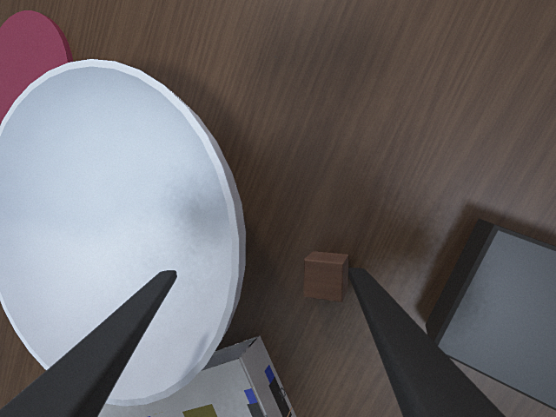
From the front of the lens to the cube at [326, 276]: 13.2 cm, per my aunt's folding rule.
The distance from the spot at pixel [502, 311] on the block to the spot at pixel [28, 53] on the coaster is 30.1 cm.
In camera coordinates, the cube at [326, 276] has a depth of 13.2 cm.
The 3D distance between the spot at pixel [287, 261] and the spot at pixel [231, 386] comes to 6.5 cm.
